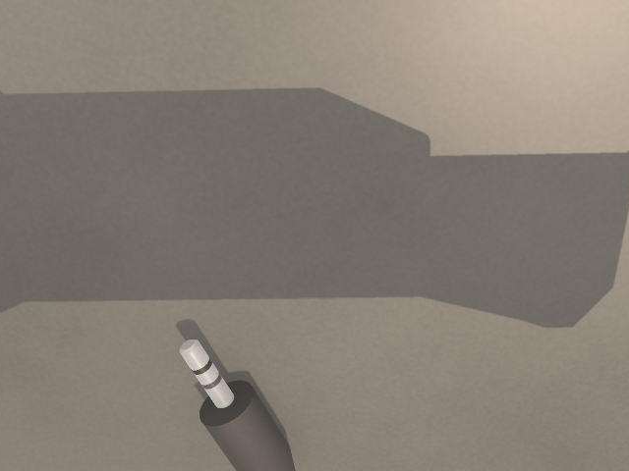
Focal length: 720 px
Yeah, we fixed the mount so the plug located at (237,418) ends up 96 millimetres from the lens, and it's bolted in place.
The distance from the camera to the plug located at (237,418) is 96 millimetres.
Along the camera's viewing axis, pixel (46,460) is 114 millimetres out.
